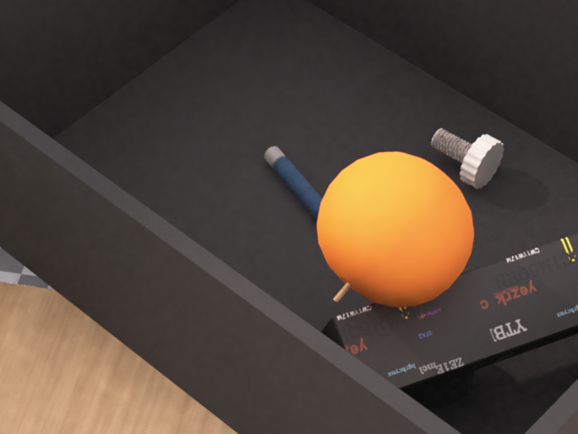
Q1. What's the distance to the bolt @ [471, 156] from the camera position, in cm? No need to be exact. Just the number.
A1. 89

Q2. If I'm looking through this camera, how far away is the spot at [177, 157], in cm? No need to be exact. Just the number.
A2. 93

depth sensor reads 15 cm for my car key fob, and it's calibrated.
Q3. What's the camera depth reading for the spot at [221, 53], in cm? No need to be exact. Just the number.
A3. 98

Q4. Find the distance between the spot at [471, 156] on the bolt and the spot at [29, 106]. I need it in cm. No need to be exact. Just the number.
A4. 24

